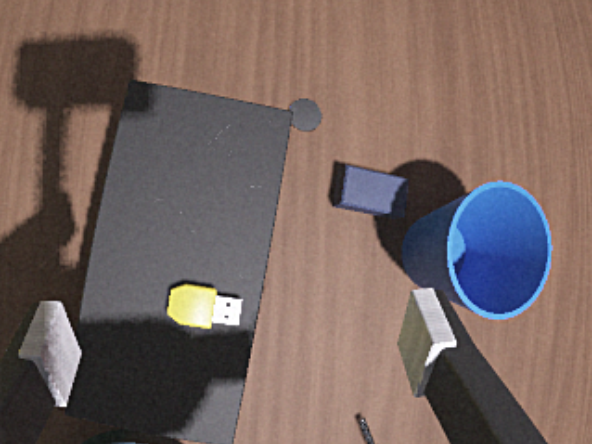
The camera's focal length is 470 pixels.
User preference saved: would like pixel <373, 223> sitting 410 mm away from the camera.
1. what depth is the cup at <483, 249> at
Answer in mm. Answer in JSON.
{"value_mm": 302}
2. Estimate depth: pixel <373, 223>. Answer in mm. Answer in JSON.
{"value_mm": 310}
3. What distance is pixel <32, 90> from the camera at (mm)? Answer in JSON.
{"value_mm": 266}
